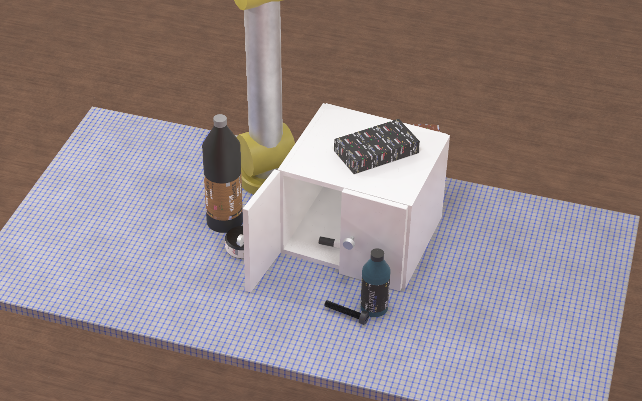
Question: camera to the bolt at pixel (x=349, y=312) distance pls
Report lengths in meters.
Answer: 2.85 meters.

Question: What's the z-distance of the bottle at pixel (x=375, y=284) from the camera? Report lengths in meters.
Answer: 2.8 meters.

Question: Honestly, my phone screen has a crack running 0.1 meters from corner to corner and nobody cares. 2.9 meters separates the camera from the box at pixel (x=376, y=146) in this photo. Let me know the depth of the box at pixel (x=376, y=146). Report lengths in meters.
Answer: 2.9 meters.

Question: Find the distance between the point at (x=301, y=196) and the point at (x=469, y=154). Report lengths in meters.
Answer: 1.8 meters.

